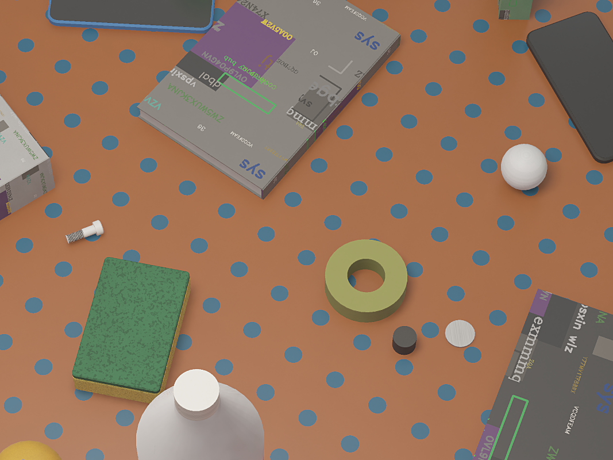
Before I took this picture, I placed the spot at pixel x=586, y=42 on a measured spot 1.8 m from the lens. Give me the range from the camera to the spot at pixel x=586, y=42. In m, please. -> From what you told me, 1.8 m.
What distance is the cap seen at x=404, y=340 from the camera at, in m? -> Depth: 1.65 m.
